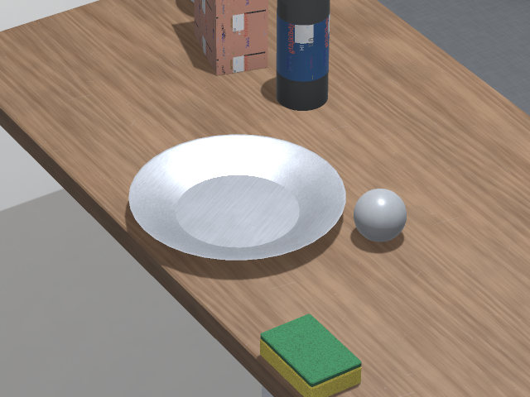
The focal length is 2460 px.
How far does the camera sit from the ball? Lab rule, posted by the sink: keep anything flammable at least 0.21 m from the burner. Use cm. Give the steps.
Actual span ≈ 5.5 cm
Opposite edges: (354, 215), (406, 215)
Span in the image = 406 - 354 = 52 px
Depth = focal length * actual span / span in the image = 2460 * 5.5 / 52 = 260.2 cm
